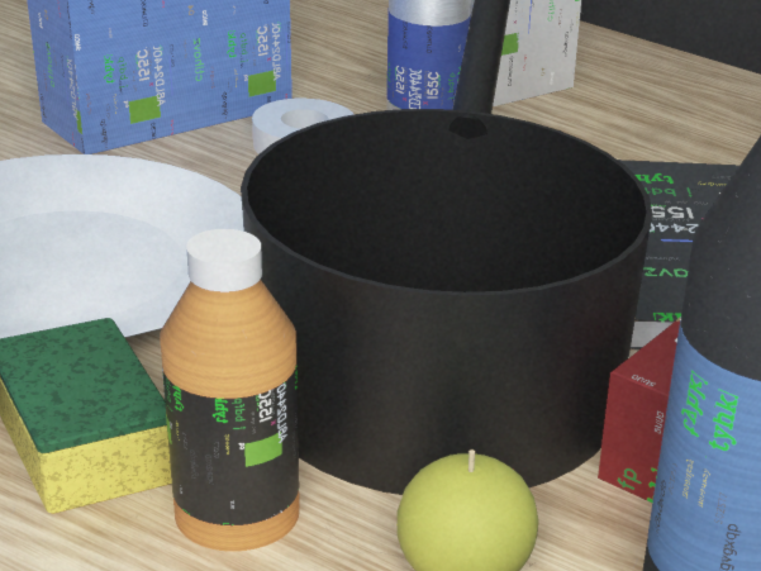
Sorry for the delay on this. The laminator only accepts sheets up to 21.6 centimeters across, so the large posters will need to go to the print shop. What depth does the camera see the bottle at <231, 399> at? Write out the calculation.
Actual size ≈ 5.5 cm
Edges: (165, 392), (297, 388)
Size in the image = √((297 - 165)² + (392 - 388)²) = 132 px
Focal length ≈ 1510 px
Depth = focal length · actual size / size in the image = 1510 · 5.5 / 132 = 62.9 cm
